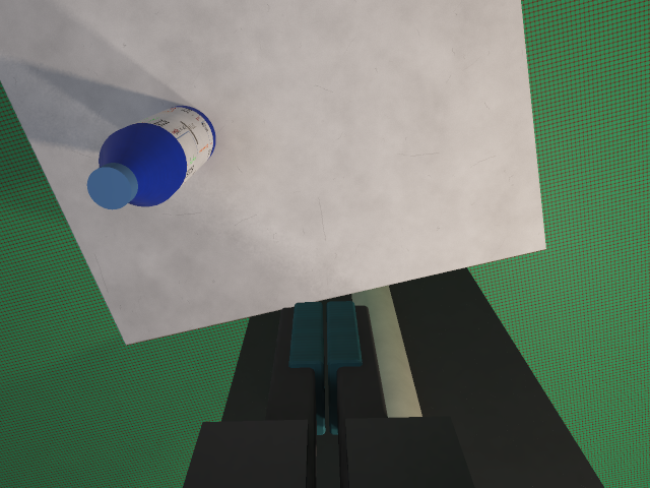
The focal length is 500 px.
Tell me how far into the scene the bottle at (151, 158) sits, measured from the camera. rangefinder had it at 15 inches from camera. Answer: 15 inches
